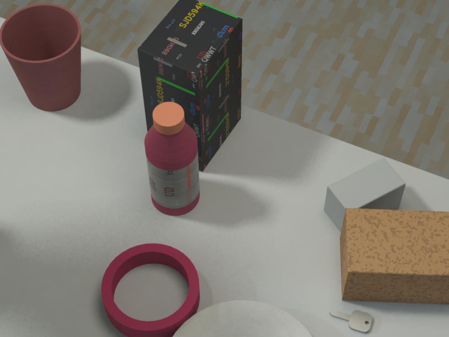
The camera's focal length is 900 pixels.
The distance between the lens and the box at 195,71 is 851 millimetres.
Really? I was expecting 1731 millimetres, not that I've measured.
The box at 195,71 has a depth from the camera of 851 millimetres.
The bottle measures 51 millimetres across.
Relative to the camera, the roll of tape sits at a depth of 902 millimetres.
